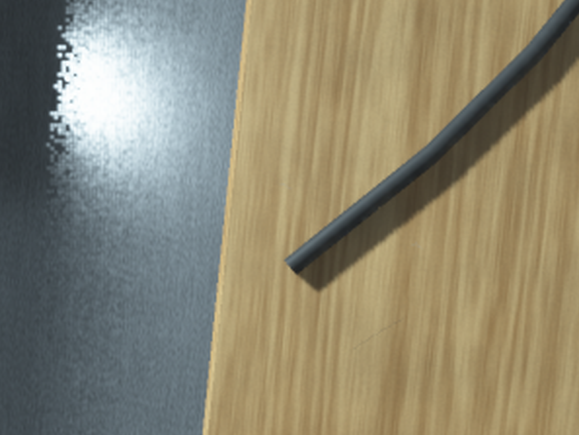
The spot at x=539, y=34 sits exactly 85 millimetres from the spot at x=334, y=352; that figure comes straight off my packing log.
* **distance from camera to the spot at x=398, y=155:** 132 millimetres
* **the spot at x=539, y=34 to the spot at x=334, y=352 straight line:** 85 millimetres
